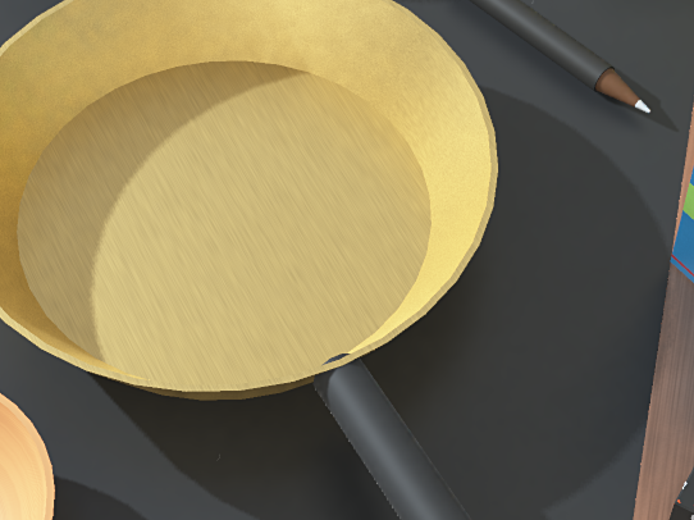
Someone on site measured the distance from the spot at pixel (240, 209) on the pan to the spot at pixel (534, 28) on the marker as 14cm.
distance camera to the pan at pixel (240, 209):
65.5cm.
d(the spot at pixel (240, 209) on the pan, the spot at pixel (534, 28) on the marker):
14cm.
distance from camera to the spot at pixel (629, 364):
61.9cm.
